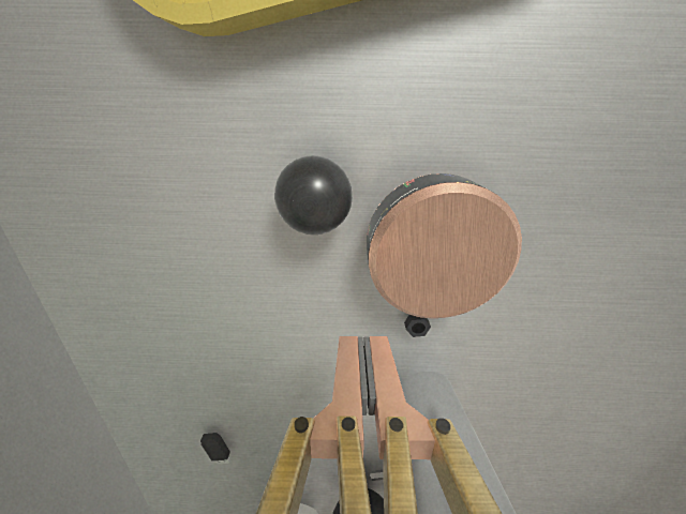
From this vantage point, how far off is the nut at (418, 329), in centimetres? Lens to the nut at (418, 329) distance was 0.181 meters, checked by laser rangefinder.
18.1
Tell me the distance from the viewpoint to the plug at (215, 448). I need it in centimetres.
23.5
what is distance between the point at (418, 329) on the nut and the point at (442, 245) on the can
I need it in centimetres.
7.3
